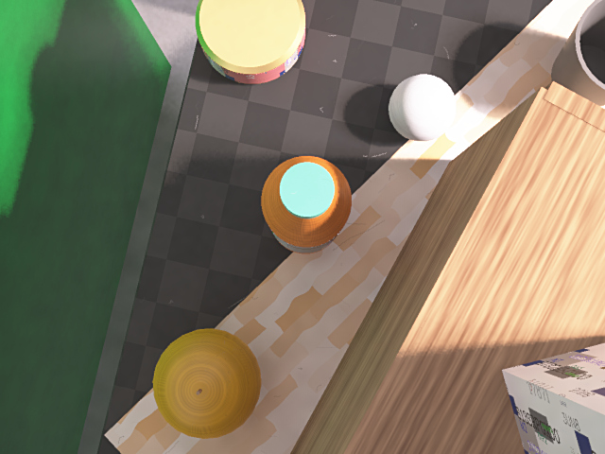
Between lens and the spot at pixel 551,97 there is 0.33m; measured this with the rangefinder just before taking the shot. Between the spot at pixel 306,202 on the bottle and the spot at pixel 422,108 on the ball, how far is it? It comes to 0.169m.
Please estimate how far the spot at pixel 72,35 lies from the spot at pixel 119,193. Straight line: 0.371m.
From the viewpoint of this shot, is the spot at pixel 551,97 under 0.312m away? No
